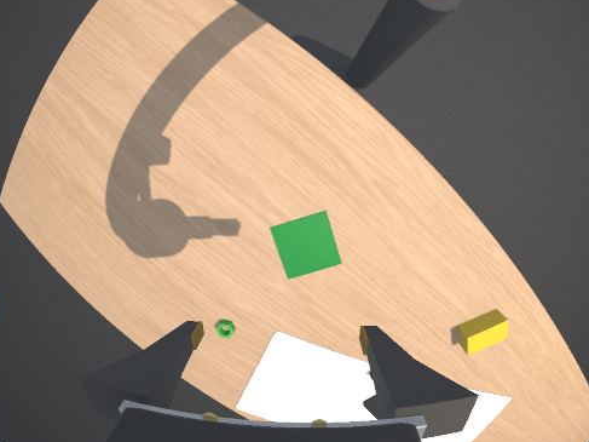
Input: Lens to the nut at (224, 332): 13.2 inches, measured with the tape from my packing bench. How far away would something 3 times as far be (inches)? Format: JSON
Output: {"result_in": 39.6}
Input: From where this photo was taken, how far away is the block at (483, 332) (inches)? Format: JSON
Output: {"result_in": 11.8}
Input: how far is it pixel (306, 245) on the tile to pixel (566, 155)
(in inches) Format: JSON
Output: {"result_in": 37.7}
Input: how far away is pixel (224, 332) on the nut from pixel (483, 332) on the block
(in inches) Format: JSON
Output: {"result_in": 12}
